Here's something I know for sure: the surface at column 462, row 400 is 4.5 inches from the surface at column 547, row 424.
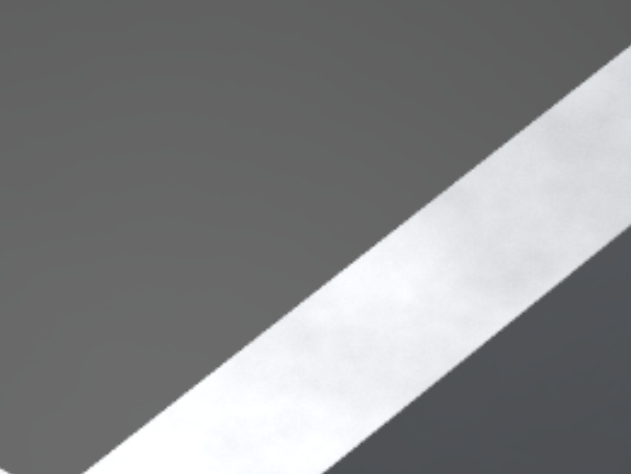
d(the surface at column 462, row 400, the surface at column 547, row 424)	4.5 inches
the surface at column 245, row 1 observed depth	12.9 inches
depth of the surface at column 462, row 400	54.7 inches
